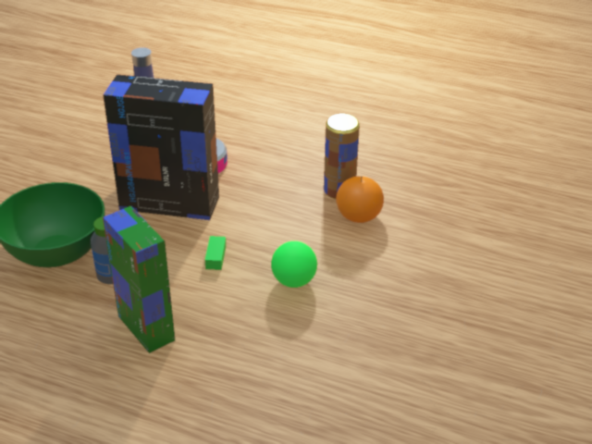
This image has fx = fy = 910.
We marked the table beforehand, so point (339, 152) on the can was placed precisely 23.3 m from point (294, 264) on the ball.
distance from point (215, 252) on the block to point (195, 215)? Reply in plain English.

Somewhere around 11.1 centimeters.

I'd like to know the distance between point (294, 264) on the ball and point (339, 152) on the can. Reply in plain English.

It looks closer to 23.3 centimeters, so I'd double-check that 23.3 m.

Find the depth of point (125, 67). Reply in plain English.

Maybe 181.9 centimeters.

